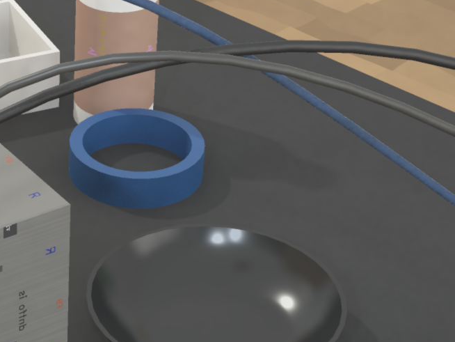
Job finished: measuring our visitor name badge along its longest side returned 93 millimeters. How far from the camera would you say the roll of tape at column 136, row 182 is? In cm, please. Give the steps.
True size ~ 9.1 cm
Endpoints: (69, 158), (203, 158)
Apparent size = 203 - 69 = 134 px
Focal length ~ 1660 px
Distance from the camera = focal length * true size / apparent size = 1660 * 9.1 / 134 = 112.7 cm
